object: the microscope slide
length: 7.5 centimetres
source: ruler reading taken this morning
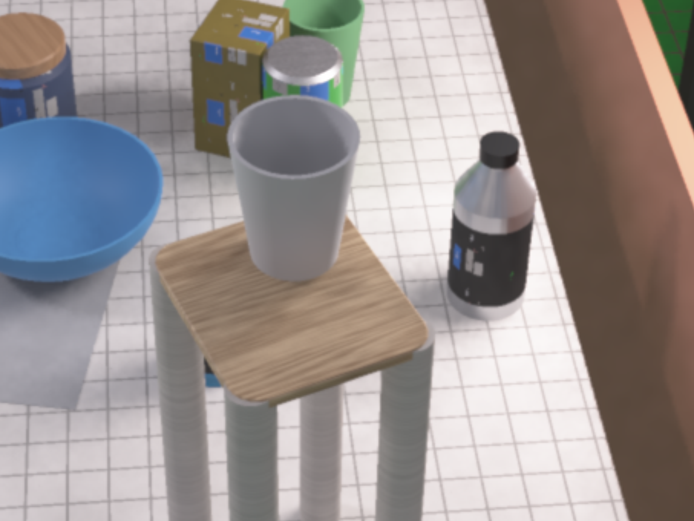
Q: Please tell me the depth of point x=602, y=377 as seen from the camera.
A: 170.2 centimetres
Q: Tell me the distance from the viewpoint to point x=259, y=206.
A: 102.5 centimetres
